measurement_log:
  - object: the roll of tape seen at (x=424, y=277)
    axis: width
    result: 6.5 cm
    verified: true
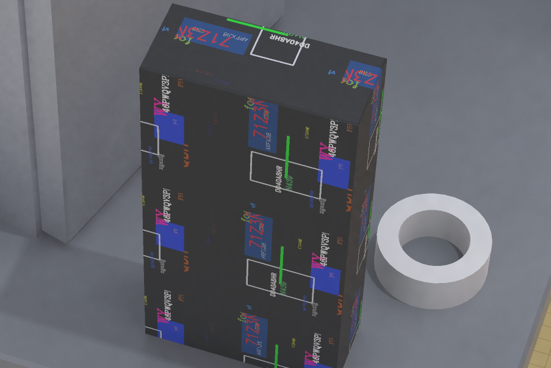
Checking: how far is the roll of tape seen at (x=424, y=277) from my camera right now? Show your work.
Real span = 6.5 cm (your figure)
Edges: (376, 244), (489, 258)
Apparent span = √((489 − 376)² + (258 − 244)²) = 114 px
Focal length ≈ 2260 px
Distance = focal length × real span / apparent span = 2260 × 6.5 / 114 = 128.9 cm
